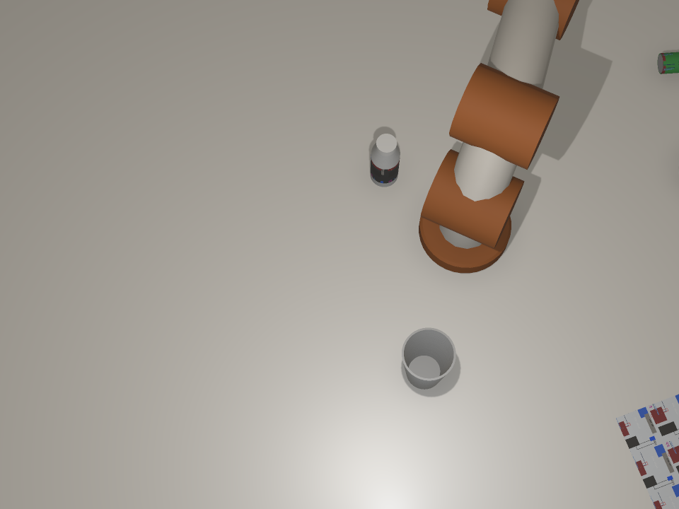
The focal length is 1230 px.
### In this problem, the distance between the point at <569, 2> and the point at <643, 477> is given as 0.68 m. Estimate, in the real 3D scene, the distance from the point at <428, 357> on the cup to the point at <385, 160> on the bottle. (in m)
About 0.29 m.

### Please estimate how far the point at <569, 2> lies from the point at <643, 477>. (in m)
0.68 m.

